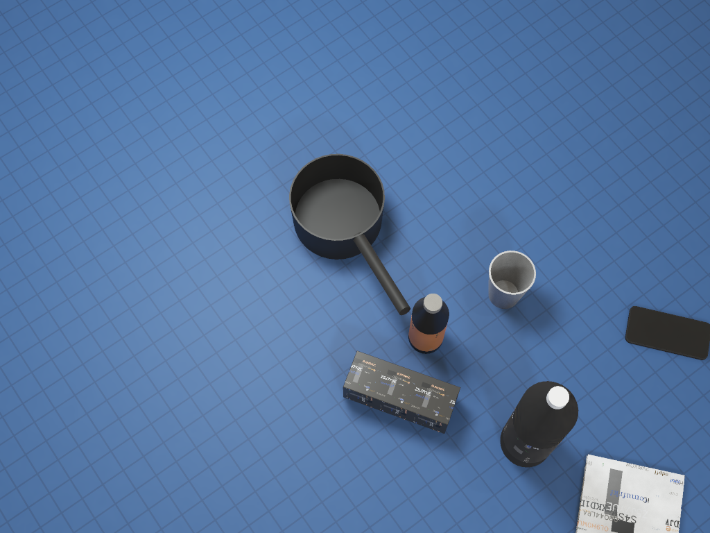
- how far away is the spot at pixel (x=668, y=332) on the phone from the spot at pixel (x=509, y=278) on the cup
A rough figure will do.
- 0.3 m
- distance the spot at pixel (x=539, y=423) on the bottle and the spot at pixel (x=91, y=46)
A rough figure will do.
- 1.2 m
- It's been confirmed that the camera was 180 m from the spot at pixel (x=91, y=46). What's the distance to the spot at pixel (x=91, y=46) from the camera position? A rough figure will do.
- About 2.1 m, going by the photo. Is 180 m a typo?
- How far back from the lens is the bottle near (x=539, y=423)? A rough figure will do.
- 1.6 m
